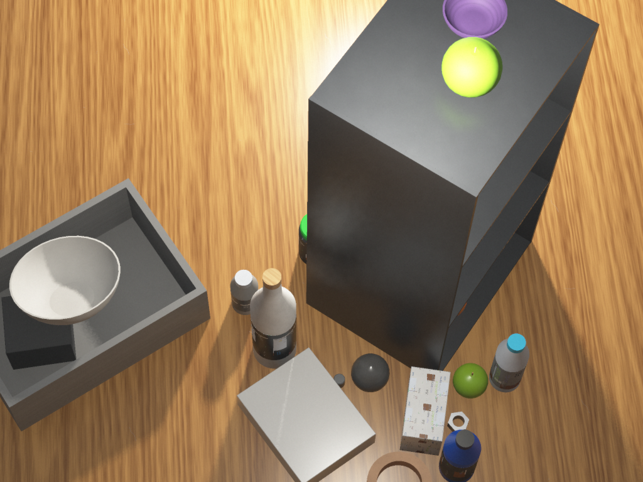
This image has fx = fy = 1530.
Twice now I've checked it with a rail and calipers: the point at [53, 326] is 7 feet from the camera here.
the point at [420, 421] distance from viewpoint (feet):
7
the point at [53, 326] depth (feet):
7
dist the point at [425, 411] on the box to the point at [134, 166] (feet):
2
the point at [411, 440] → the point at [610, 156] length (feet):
2
